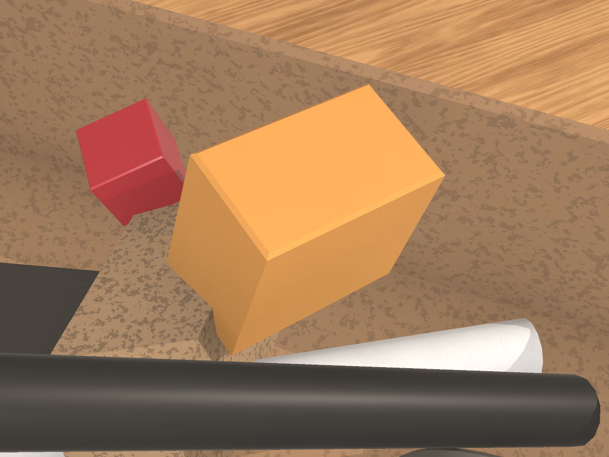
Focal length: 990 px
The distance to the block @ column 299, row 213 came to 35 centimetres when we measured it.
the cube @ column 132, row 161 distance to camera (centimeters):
42
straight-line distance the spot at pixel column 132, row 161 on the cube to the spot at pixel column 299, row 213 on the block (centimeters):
10
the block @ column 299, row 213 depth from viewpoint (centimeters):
35
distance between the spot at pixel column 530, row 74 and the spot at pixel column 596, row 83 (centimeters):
4
